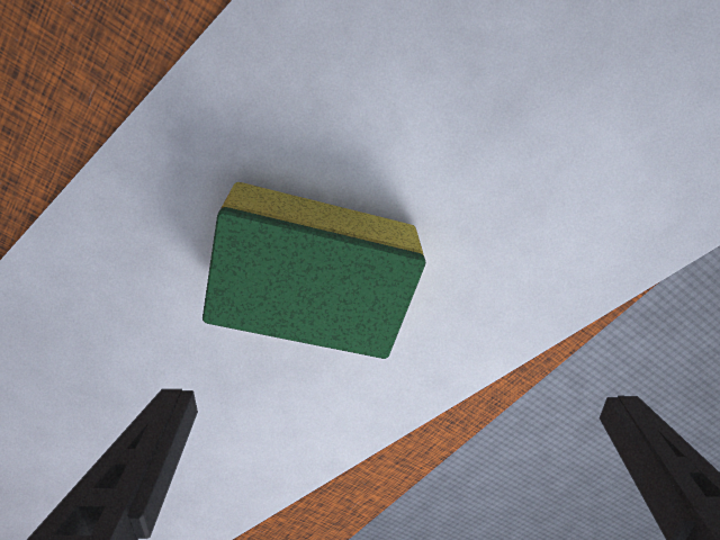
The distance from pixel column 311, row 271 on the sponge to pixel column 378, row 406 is 5.2in.
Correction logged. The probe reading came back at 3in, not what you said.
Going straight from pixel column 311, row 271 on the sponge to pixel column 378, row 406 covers 3in.
